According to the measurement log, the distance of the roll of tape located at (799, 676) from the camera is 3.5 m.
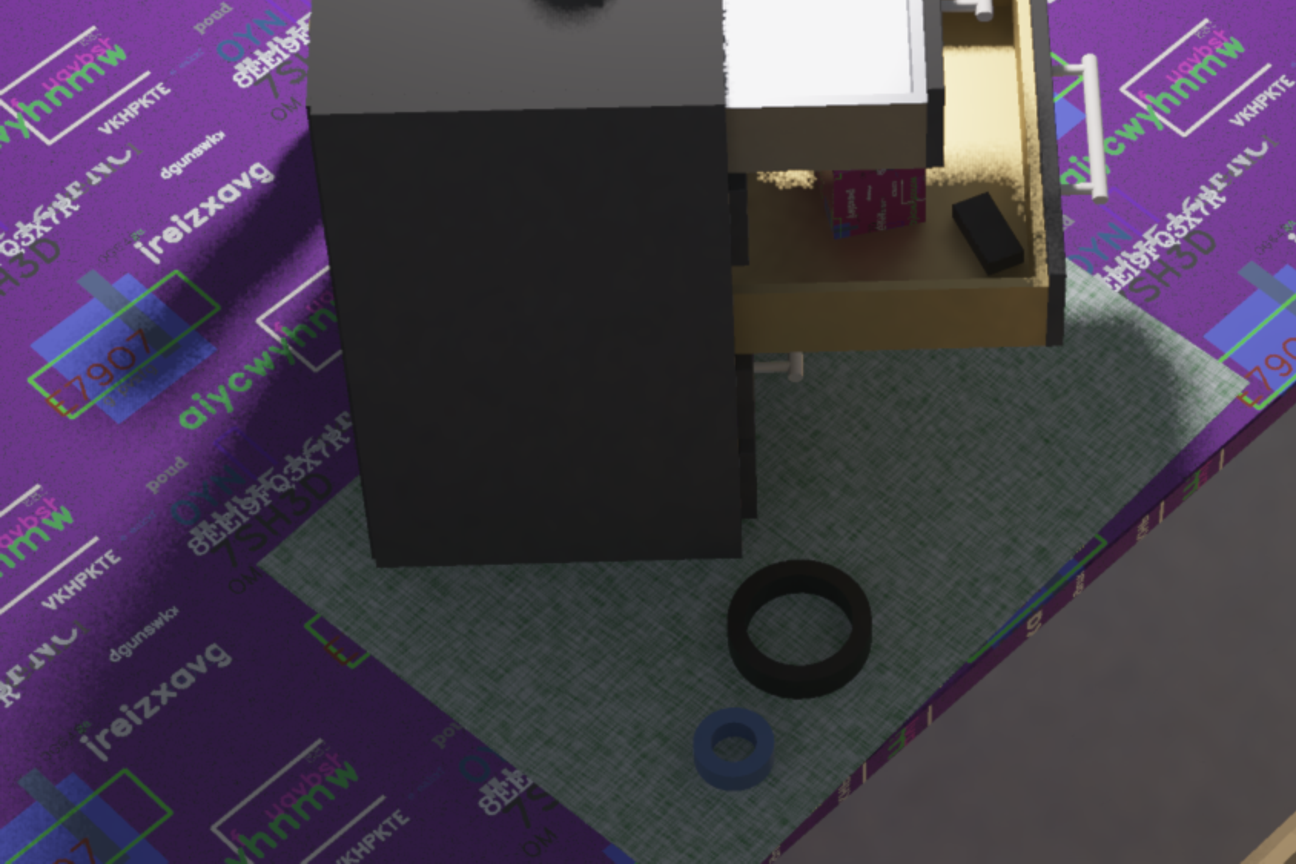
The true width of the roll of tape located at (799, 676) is 0.11 m.
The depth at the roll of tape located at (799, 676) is 3.5 m.
